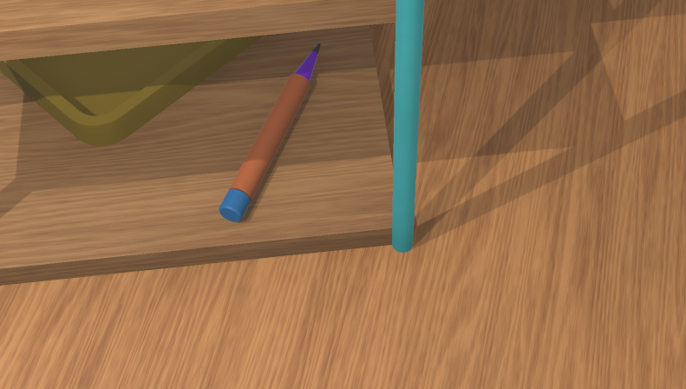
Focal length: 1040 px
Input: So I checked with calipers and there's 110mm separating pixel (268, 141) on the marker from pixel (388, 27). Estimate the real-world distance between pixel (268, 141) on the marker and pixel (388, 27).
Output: 110mm.
